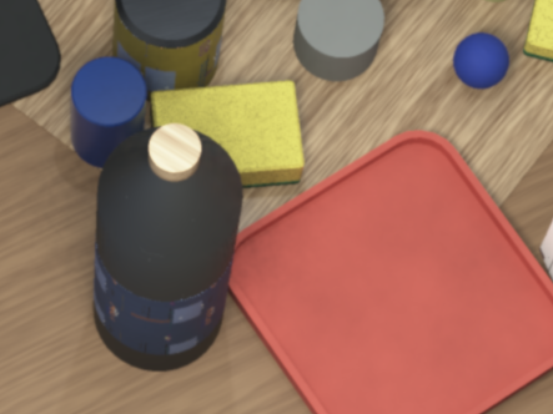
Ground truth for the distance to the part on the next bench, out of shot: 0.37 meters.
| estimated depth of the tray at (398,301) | 2.04 meters. |
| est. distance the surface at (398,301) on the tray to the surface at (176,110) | 0.2 meters. |
